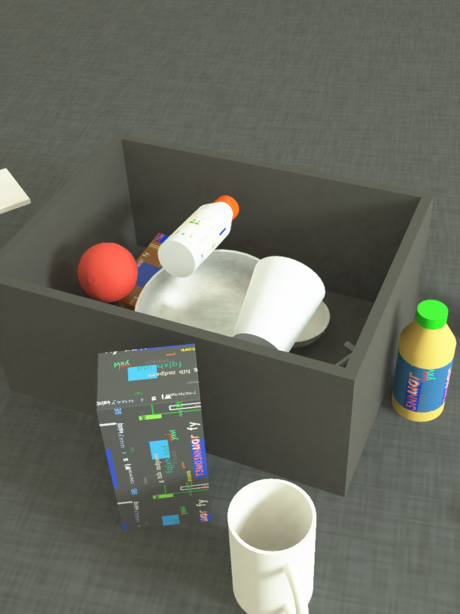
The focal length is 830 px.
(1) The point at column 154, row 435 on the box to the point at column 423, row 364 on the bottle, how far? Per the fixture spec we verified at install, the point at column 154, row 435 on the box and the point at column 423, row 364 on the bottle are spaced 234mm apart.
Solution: 234mm
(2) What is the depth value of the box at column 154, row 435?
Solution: 575mm
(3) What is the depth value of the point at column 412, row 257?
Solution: 697mm
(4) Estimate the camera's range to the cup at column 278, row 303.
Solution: 638mm
